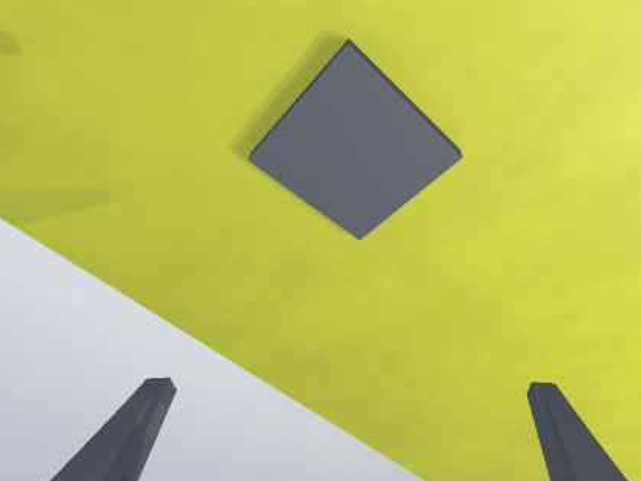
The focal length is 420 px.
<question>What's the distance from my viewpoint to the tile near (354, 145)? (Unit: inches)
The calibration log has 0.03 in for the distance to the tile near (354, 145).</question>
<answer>It looks closer to 8.3 in, so I'd double-check that 0.03 in.</answer>
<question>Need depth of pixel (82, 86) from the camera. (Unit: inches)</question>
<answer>about 8.7 in</answer>
